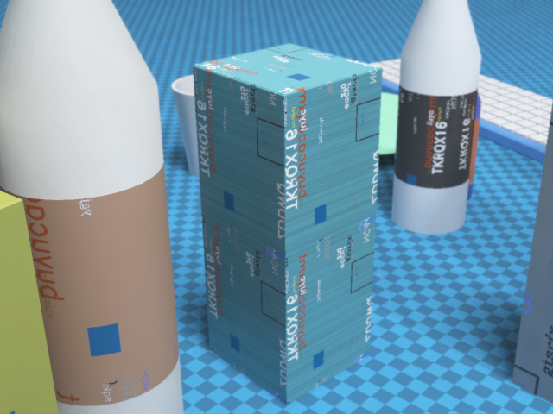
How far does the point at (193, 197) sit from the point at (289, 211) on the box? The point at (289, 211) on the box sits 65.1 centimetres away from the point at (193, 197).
65.1 centimetres
